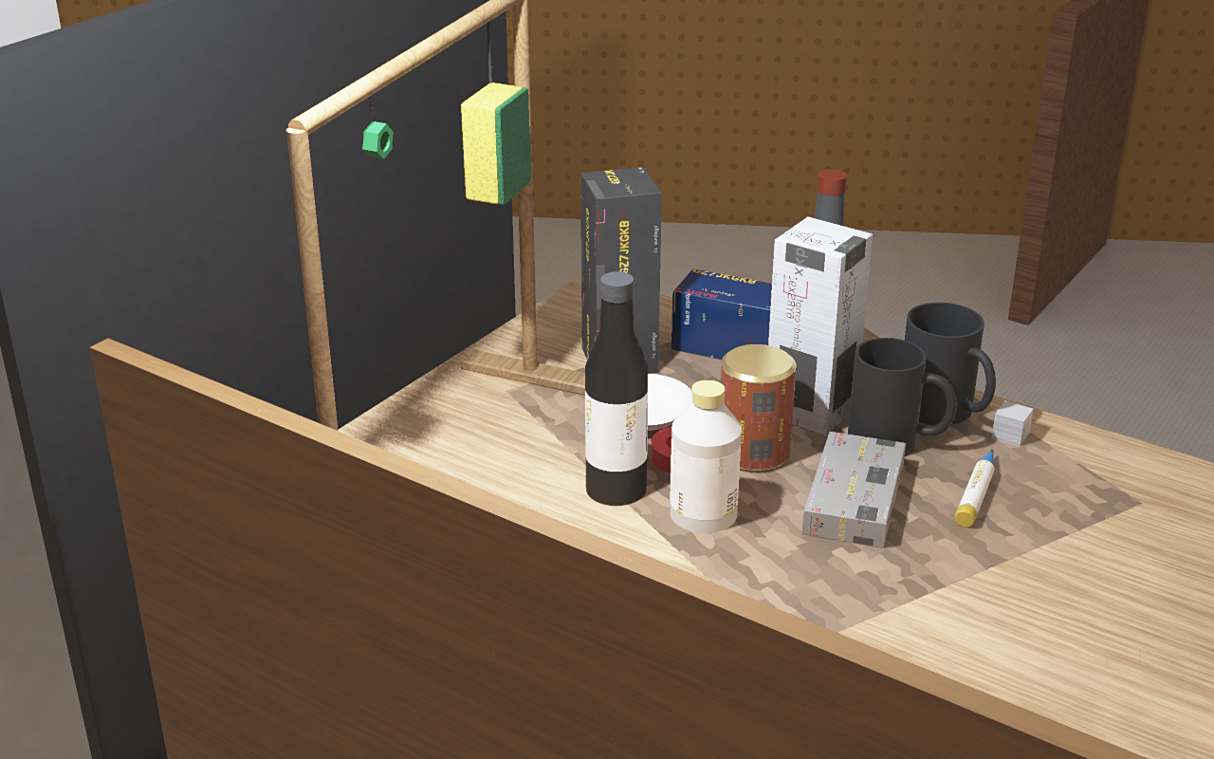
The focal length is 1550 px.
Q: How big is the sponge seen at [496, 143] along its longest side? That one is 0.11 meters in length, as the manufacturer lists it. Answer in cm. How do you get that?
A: True size ≈ 11.0 cm (as stated)
No estimate is needed, so the answer is 11.0 cm.
